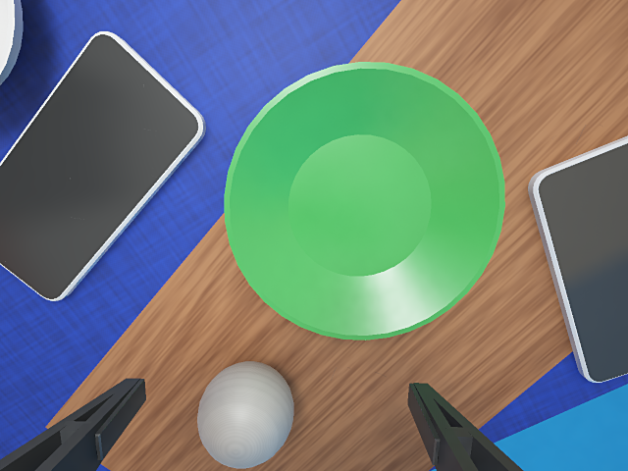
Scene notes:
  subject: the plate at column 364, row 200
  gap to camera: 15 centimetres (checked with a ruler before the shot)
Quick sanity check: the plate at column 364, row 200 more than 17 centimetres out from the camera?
No.
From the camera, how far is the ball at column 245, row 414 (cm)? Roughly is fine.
The camera is 14 centimetres from the ball at column 245, row 414.
